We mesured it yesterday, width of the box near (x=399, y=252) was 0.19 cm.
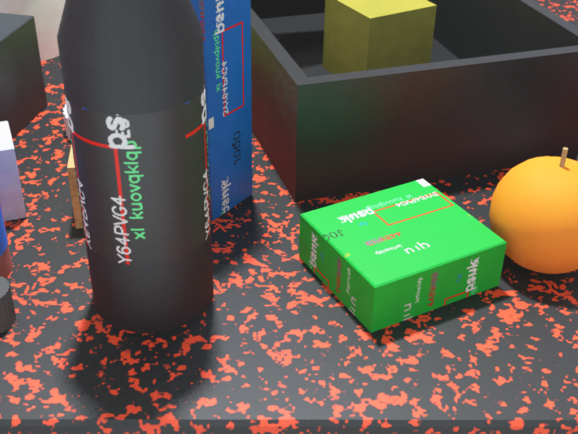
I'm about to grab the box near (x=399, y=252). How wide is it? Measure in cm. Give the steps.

0.19 cm can't be right, so I'll go by the picture.
Depth ≈ 44.0 cm
Edges: (320, 279), (477, 220)
Apparent size = √((477 − 320)² + (279 − 220)²) = 168 px
Focal length ≈ 860 px
Real size = depth × apparent size / focal length = 44.0 × 168 / 860 = 8.6 cm
